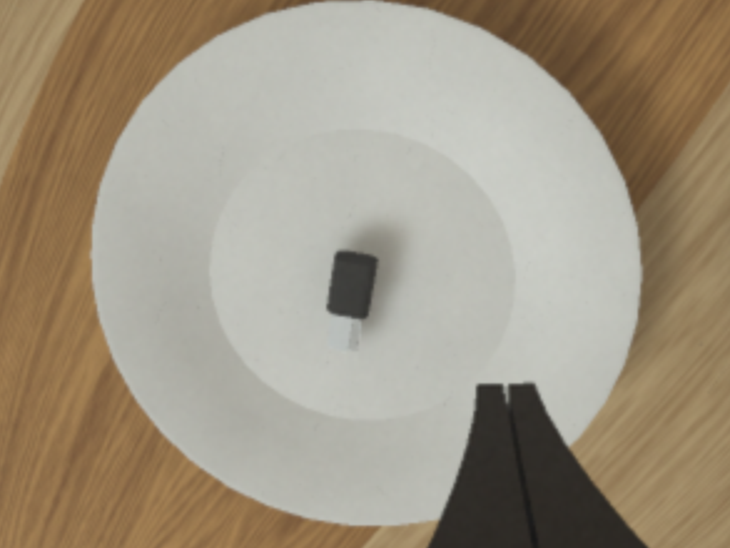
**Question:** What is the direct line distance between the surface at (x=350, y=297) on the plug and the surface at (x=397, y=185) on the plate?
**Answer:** around 4.5cm

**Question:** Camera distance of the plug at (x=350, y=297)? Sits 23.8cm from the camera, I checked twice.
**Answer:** 23.8cm

